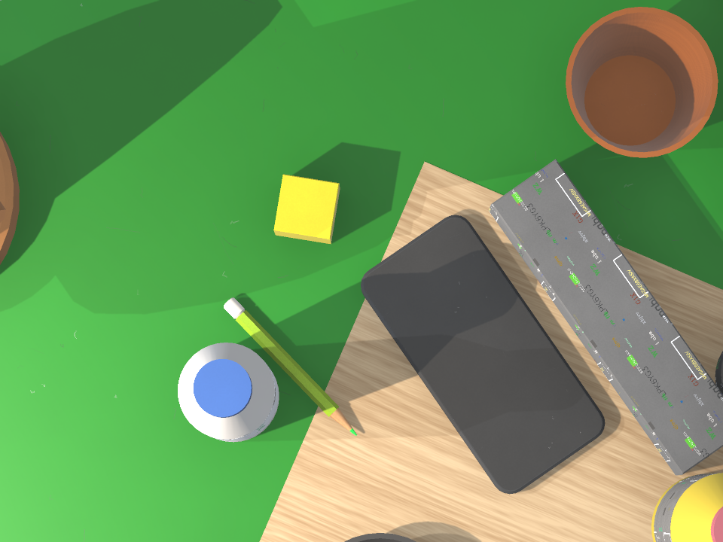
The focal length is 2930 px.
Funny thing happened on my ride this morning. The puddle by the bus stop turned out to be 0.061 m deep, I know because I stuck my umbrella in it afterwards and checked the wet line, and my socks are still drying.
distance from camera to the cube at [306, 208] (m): 1.61
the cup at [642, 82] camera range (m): 1.64
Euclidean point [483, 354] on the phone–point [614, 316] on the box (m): 0.08
